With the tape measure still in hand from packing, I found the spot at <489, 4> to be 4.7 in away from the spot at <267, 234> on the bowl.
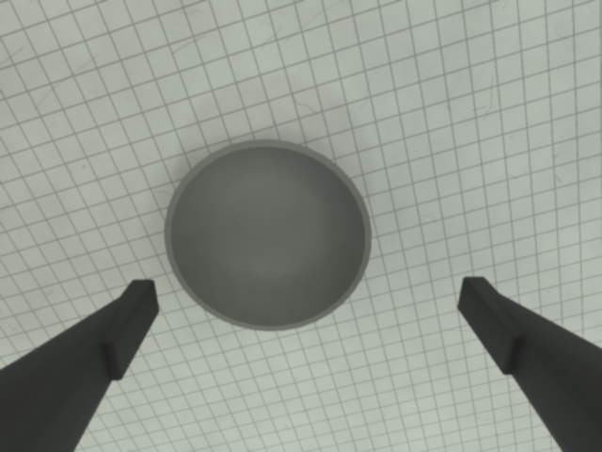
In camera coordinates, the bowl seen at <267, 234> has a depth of 6.2 in.
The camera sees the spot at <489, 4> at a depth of 5.2 in.
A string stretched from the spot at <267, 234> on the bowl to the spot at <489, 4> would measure 4.7 in.
